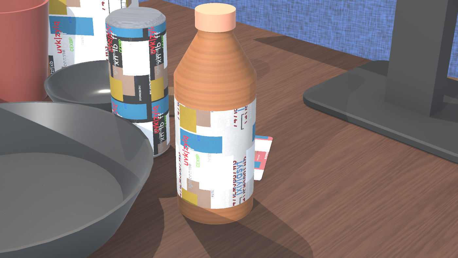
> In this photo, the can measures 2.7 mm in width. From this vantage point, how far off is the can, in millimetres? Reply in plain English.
I'd say 581 mm.
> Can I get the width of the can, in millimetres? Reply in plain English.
2.7 mm can't be right. It looks like about 52 mm.
